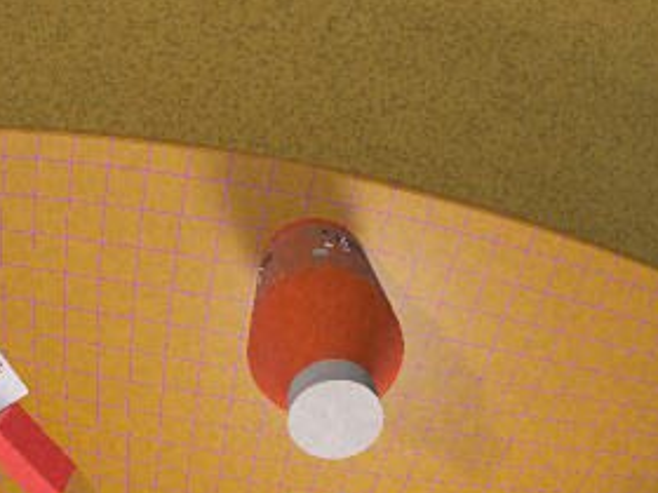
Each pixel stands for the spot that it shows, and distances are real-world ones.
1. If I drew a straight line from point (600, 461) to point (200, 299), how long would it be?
13.1 inches.
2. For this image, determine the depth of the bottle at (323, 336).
6.7 inches.
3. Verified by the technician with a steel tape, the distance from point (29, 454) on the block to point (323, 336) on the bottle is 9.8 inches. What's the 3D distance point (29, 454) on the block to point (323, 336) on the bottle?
9.8 inches.
